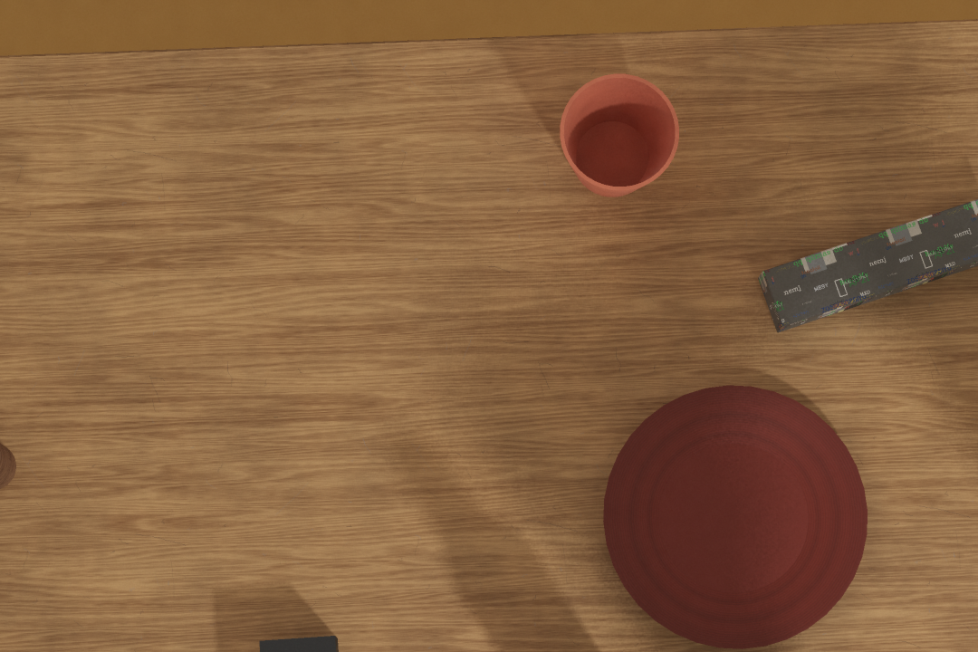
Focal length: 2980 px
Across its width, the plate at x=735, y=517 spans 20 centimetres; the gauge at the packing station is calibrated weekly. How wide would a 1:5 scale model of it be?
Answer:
4 centimetres
